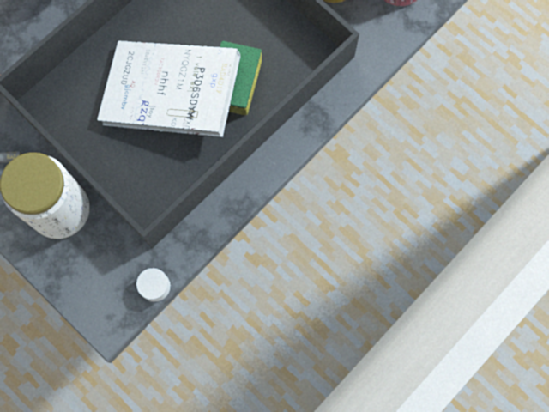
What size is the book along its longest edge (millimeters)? 180 millimetres.
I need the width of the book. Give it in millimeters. 126 millimetres.
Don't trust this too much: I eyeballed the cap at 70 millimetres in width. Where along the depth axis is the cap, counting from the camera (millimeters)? 1080 millimetres.
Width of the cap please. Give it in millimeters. 44 millimetres.
